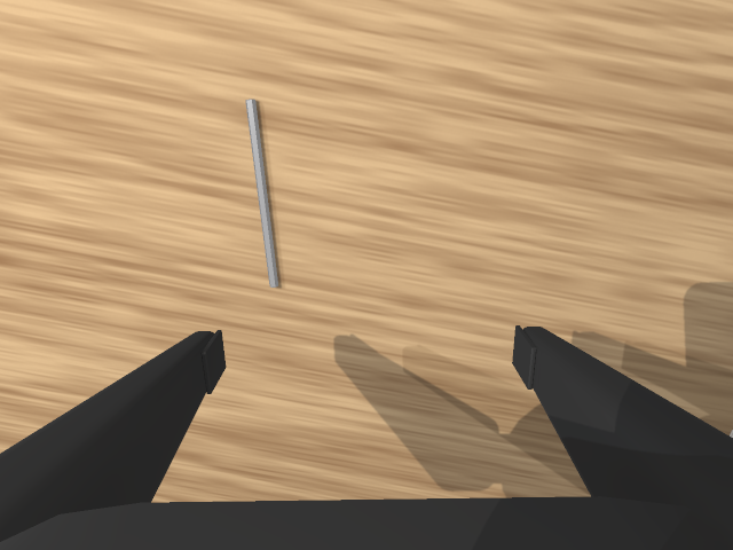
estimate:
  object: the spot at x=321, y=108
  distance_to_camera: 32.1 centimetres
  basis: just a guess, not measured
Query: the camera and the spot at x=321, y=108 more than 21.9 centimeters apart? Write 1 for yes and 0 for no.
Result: 0
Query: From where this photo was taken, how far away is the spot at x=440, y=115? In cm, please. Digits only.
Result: 16.3
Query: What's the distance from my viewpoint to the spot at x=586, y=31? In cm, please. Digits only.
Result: 15.3
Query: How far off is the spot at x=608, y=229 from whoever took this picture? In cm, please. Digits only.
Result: 17.4
